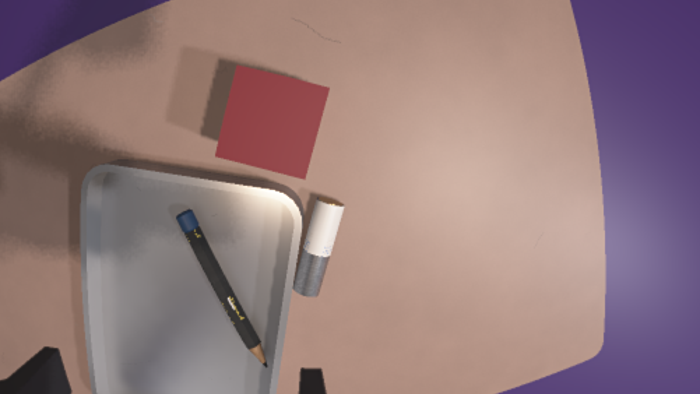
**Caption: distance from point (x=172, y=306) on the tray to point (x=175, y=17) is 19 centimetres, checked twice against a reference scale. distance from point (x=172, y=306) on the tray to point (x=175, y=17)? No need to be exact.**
You said it's 19 centimetres.

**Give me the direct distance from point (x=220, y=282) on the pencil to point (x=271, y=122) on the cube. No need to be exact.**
I get 11 centimetres.

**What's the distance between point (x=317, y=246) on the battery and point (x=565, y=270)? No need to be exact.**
Straight line: 18 centimetres.

